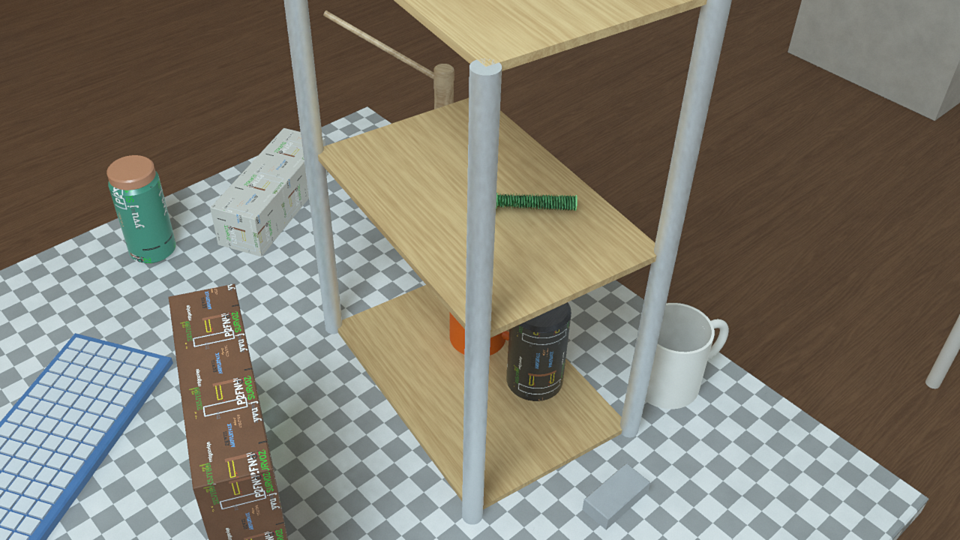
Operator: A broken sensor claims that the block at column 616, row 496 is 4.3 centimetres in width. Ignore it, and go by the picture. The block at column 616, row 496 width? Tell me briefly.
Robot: 3.7 centimetres, roughly.
